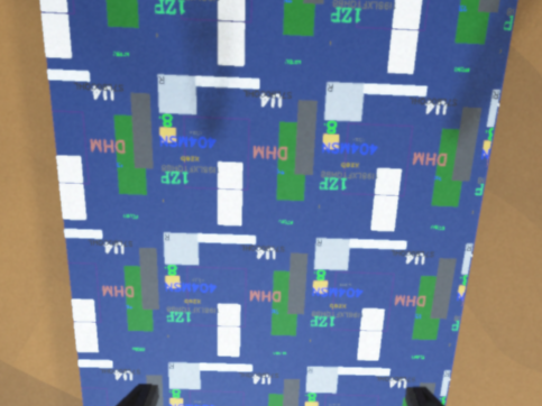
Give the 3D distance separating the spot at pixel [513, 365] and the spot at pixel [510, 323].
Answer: 0.02 metres.
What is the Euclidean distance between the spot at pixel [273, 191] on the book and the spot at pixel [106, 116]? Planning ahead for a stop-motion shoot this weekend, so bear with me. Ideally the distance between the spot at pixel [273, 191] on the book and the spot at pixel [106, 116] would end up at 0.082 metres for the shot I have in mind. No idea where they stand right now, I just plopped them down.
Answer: 0.058 metres.
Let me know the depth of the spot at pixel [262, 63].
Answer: 0.161 metres.
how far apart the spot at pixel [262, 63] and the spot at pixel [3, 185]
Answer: 0.101 metres.
